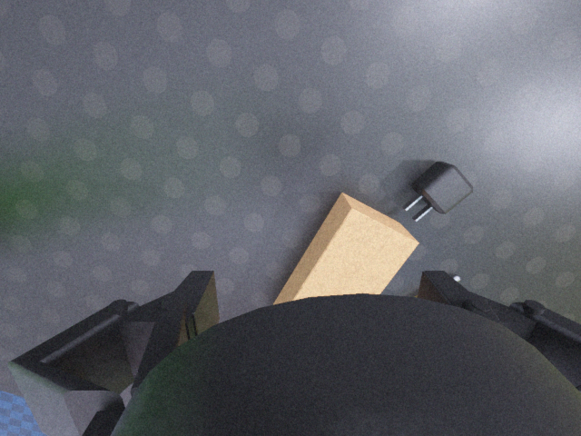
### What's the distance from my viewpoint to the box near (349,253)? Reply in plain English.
Roughly 20.1 cm from the viewpoint.

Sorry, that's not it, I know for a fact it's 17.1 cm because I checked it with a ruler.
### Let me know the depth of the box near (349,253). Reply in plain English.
17.1 cm from the camera.

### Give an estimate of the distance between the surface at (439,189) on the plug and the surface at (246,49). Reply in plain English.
It comes to 14 cm.

